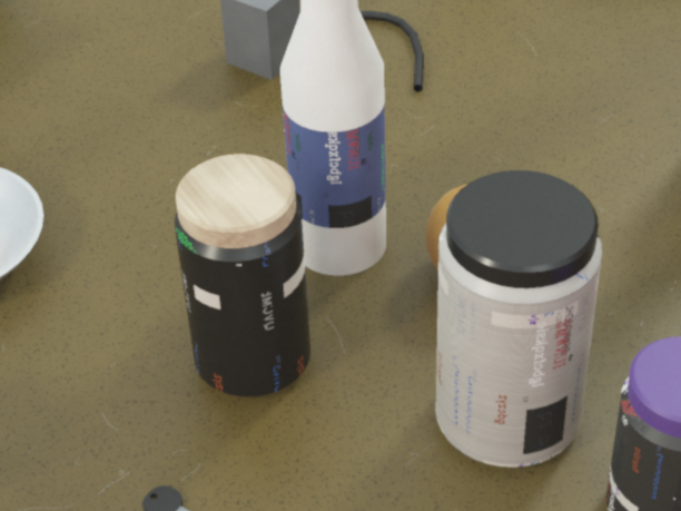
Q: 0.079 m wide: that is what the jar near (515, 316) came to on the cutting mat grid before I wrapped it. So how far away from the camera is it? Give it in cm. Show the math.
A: Actual size = 7.9 cm, as given
Edges: (437, 317), (593, 320)
Size in the image = sqrt((593 - 437)^2 + (320 - 317)^2) = 156 px
Focal length ≈ 1470 px
Depth = focal length * actual size / size in the image = 1470 * 7.9 / 156 = 74.4 cm
